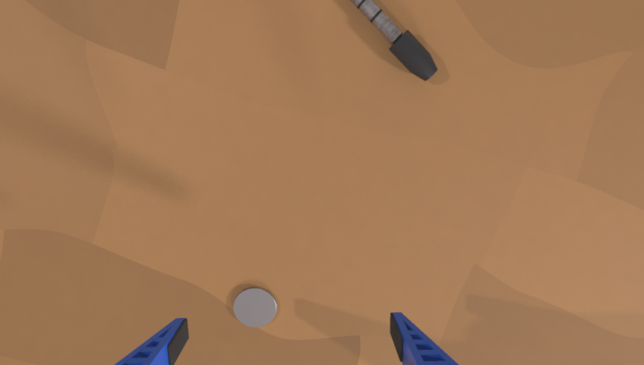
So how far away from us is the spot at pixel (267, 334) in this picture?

about 0.18 meters

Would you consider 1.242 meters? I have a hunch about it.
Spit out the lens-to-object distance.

about 0.18 meters

